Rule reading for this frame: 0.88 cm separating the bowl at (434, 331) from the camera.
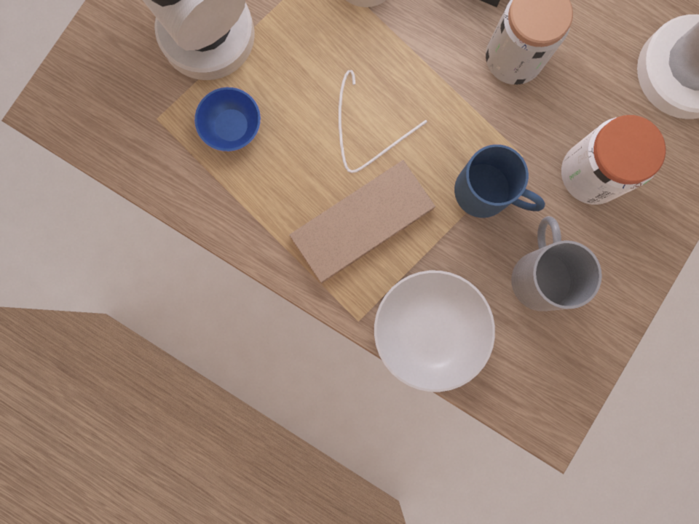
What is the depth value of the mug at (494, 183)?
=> Approx. 0.89 metres.
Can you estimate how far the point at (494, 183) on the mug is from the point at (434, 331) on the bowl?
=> Approx. 0.21 metres.
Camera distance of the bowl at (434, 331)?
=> That 0.88 cm doesn't fit this picture. I'd estimate 0.88 metres.
